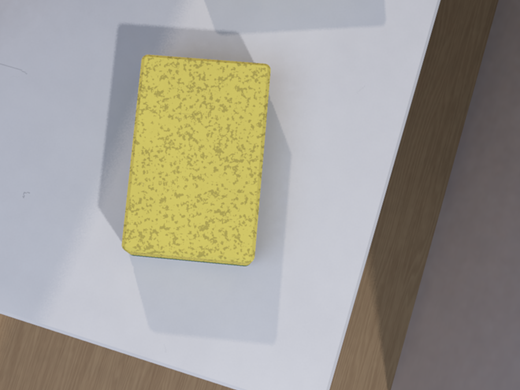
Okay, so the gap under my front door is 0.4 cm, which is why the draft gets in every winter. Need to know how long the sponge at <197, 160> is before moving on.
11 cm
